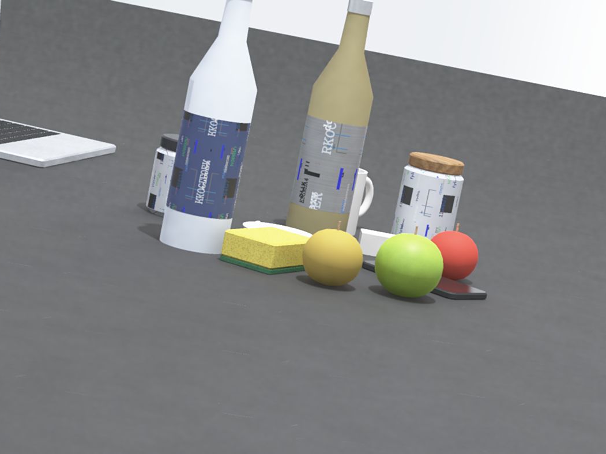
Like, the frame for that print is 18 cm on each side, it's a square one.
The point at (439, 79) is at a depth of 593 cm.
